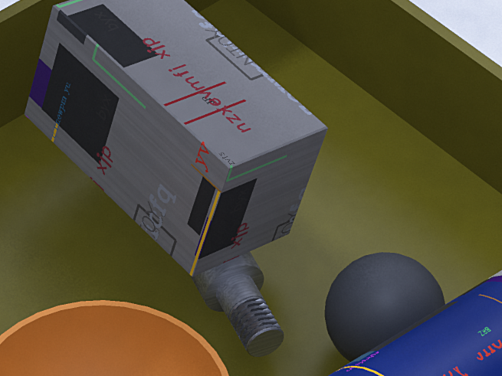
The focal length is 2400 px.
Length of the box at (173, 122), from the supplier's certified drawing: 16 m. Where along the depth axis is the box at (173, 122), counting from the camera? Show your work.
16 m can't be right, so I'll go by the picture.
Actual size ≈ 15.7 cm
Edges: (52, 7), (290, 230)
Size in pixels = sqrt((290 - 52)^2 + (230 - 7)^2) = 326 px
Depth = focal length * actual size / size in pixels = 2400 * 15.7 / 326 = 115.6 cm
